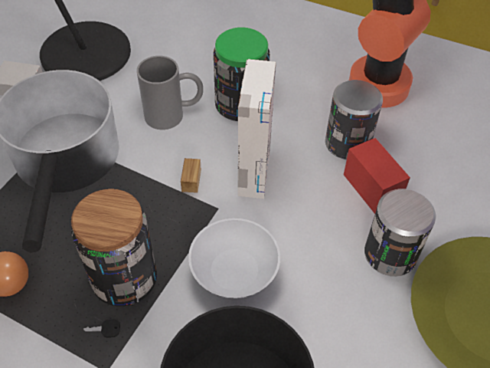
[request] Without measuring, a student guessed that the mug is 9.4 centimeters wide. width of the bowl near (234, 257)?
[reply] 12.2 centimeters.
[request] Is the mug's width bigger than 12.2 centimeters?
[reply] Nope.
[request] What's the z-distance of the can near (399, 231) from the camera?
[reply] 76 centimeters.
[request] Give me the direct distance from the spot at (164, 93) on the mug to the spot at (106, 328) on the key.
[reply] 36.6 centimeters.
